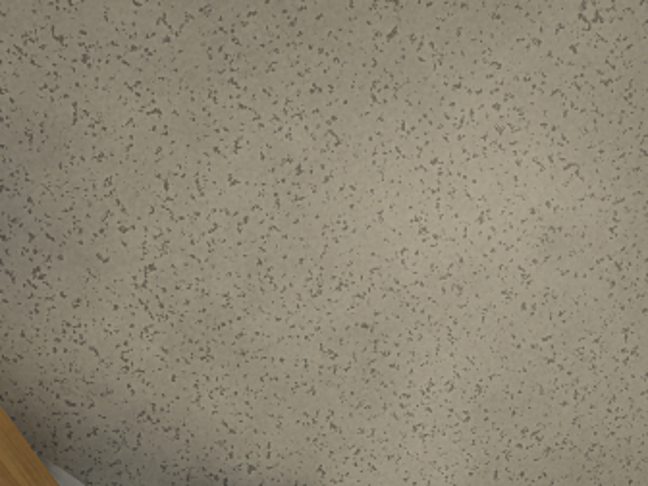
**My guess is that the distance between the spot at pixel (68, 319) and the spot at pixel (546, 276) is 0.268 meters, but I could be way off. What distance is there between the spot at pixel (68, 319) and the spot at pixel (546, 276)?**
0.1 meters

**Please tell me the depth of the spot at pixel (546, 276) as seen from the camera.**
0.105 meters

